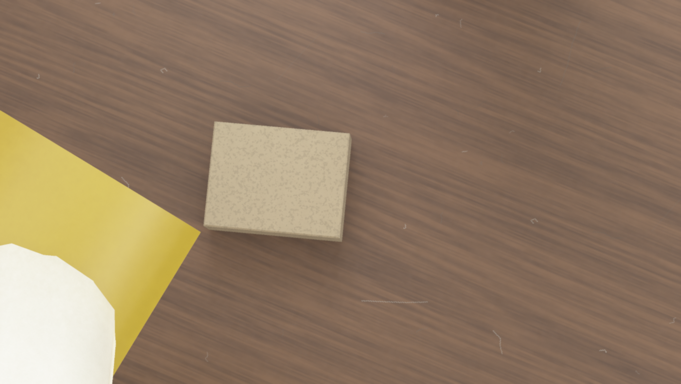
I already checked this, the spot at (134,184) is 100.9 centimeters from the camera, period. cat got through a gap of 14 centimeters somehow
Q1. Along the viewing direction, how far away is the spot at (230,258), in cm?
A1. 100.2

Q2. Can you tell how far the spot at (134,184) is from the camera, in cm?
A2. 100.9

